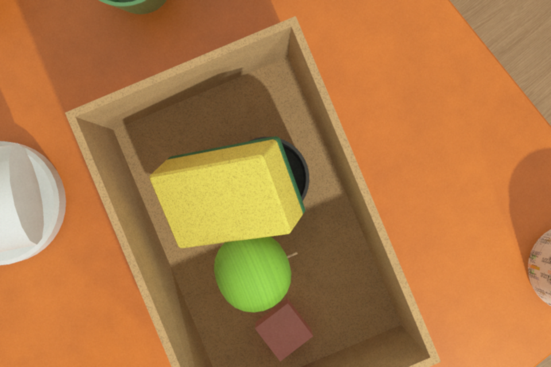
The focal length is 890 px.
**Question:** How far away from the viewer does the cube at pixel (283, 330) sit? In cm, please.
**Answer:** approx. 84.1 centimeters

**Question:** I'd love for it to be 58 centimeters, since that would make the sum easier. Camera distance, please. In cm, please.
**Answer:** approx. 84.1 centimeters

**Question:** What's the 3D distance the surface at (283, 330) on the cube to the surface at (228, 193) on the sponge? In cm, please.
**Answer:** approx. 16.7 centimeters

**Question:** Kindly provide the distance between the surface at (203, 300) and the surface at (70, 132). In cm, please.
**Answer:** approx. 21.2 centimeters

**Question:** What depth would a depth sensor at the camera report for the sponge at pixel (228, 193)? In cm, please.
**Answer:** approx. 74.7 centimeters

